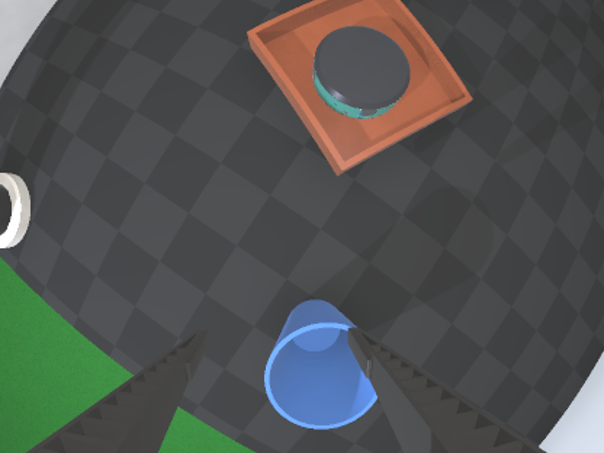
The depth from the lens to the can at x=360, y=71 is 26.2 centimetres.
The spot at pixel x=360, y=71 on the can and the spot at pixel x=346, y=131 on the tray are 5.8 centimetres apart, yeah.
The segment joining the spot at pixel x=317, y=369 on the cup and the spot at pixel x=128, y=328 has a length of 19.5 centimetres.
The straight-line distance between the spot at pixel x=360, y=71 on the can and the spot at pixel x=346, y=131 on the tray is 5.8 centimetres.
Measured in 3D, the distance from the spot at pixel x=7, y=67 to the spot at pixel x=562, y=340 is 105.1 centimetres.
